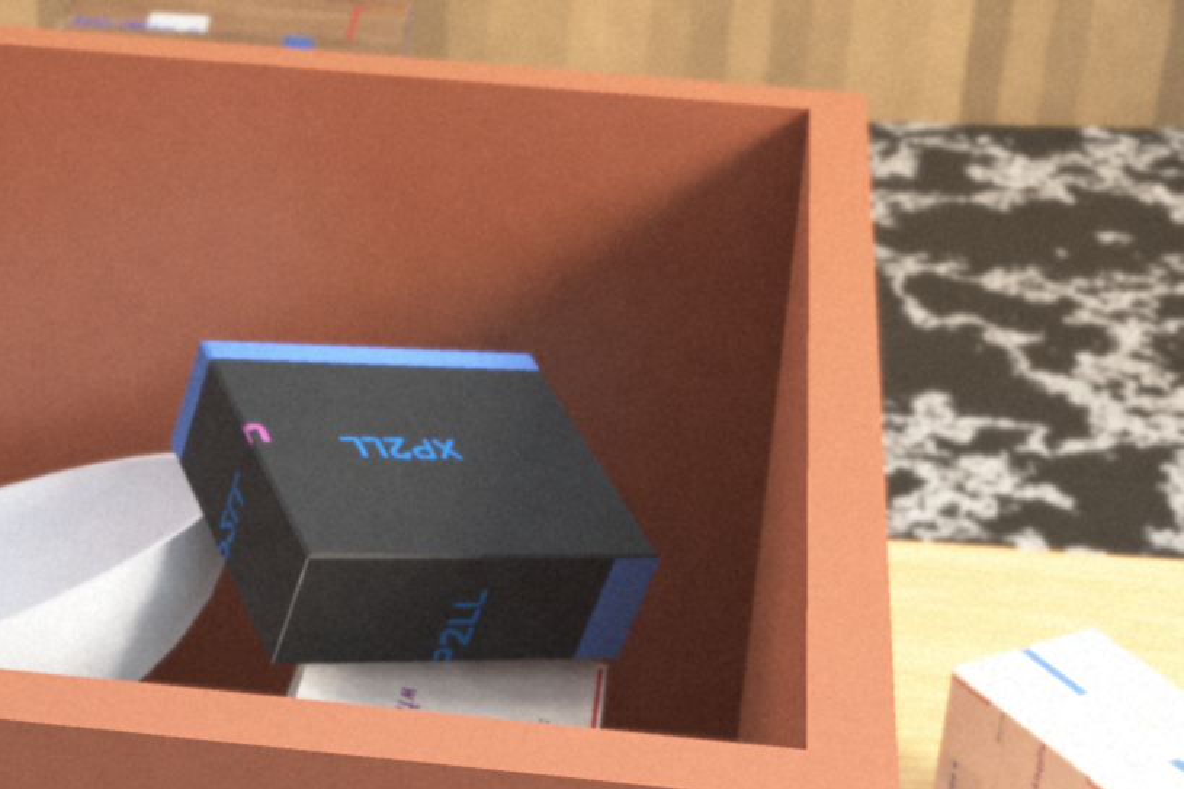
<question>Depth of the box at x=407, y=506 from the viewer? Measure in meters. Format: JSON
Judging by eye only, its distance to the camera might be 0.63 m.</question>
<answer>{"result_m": 0.55}</answer>
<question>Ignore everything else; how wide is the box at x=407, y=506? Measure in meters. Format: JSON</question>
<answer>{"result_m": 0.092}</answer>
